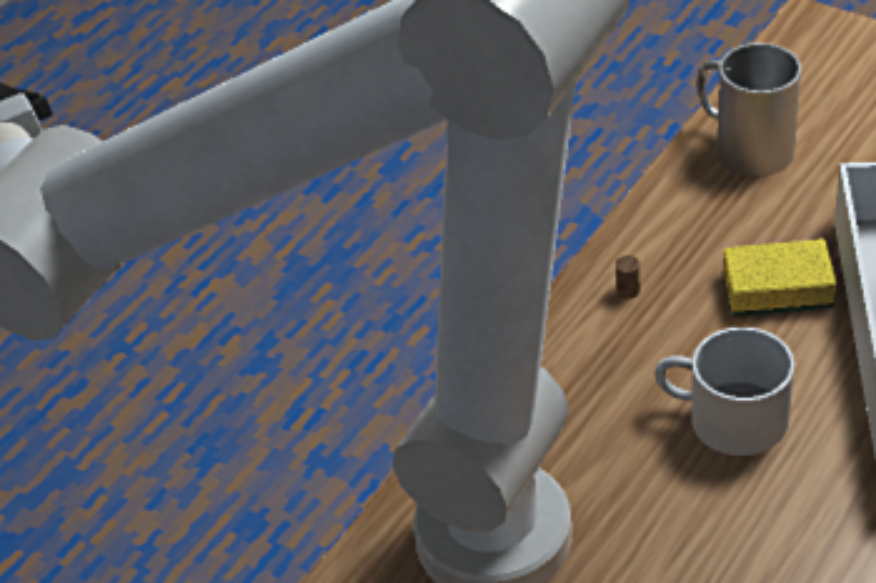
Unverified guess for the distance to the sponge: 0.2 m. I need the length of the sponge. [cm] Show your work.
Distance from the camera ~ 165.2 cm
Opposite edges: (727, 282), (831, 273)
Apparent size = sqrt((831 - 727)**2 + (282 - 273)**2) = 104 px
Focal length ~ 1680 px
Physical size = distance from the camera * apparent size / focal length = 165.2 * 104 / 1680 = 10.2 cm
